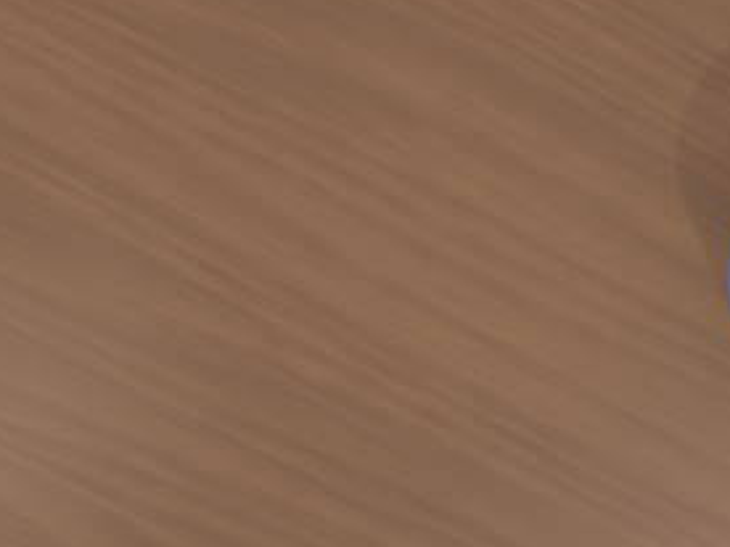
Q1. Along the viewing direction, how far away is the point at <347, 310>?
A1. 234 millimeters.

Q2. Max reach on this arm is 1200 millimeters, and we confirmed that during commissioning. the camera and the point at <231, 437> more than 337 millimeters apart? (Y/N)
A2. N.

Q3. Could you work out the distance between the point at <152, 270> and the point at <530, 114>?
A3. 75 millimeters.

